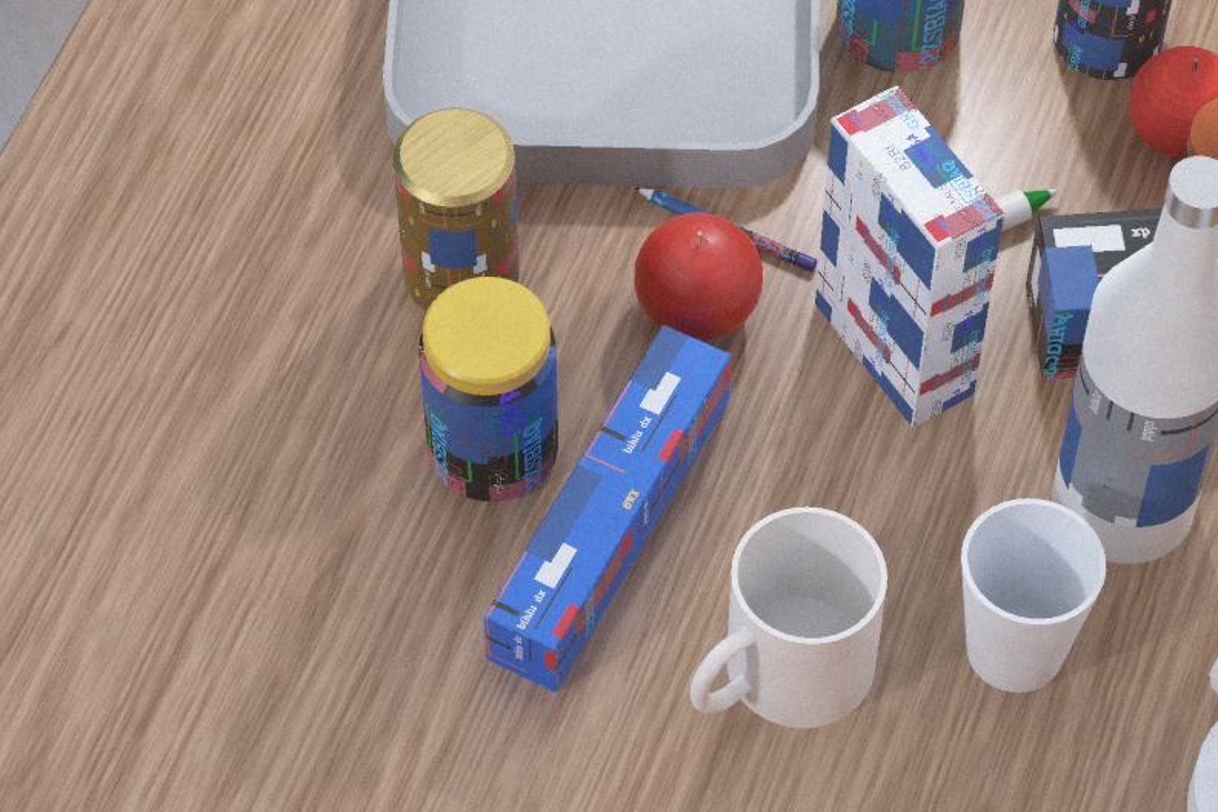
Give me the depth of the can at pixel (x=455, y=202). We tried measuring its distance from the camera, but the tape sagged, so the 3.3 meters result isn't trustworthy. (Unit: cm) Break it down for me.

Real span ≈ 6.3 cm
Endpoints: (399, 213), (515, 202)
Apparent span = √((515 − 399)² + (213 − 202)²) = 117 px
Focal length ≈ 3440 px
Distance from the camera = focal length × real span ÷ apparent span = 3440 × 6.3 ÷ 117 = 185.2 cm
